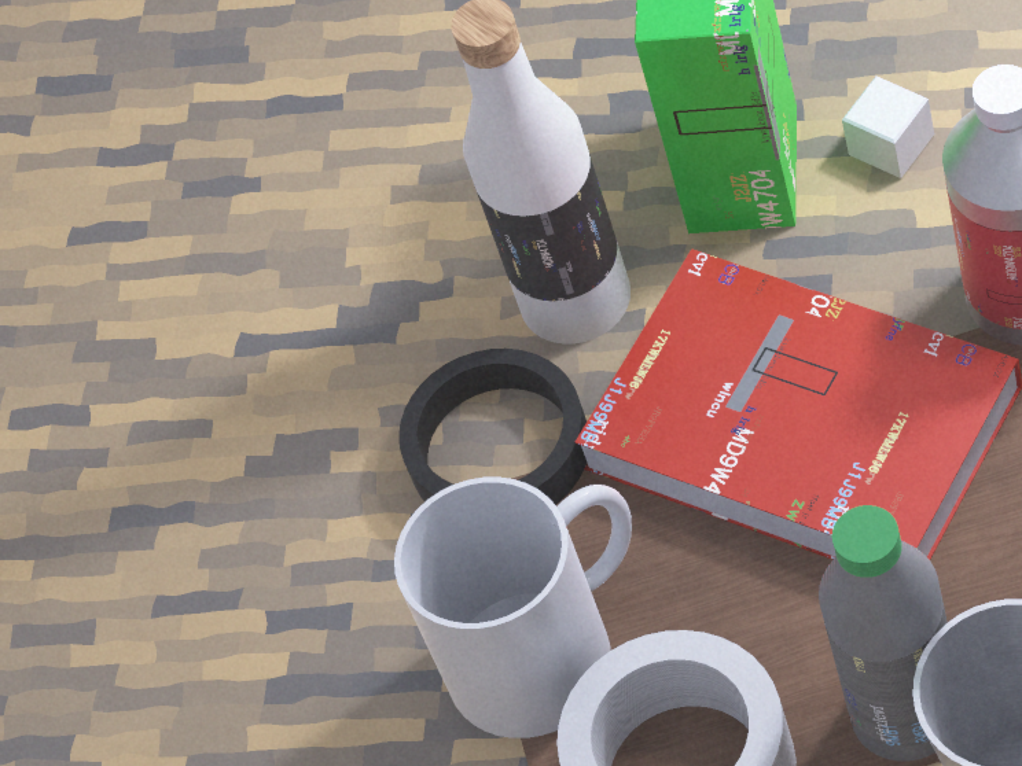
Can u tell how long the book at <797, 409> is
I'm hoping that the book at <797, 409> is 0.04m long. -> 0.19m.
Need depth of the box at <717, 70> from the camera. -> 1.72m.
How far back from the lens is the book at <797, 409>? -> 1.74m.
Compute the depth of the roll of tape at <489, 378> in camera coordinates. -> 1.78m.
